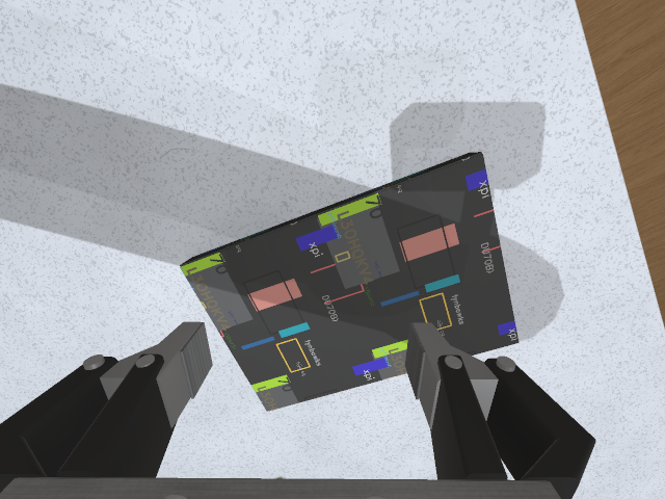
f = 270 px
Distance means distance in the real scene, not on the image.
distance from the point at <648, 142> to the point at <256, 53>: 109 cm
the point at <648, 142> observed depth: 72 cm
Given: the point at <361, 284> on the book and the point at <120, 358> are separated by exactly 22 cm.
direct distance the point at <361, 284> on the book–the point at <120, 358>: 22 cm
